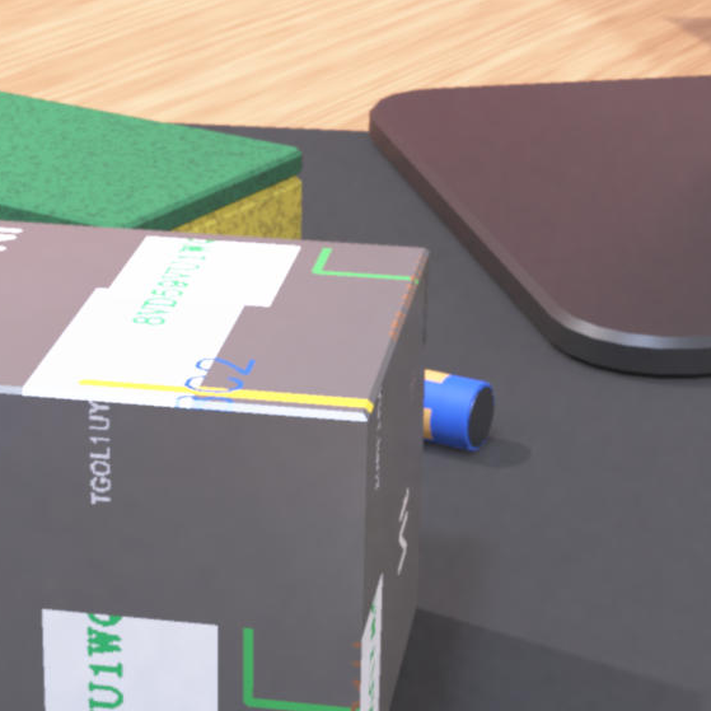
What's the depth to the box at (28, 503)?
33.3 centimeters.

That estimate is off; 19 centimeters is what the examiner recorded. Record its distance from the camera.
19 centimeters.

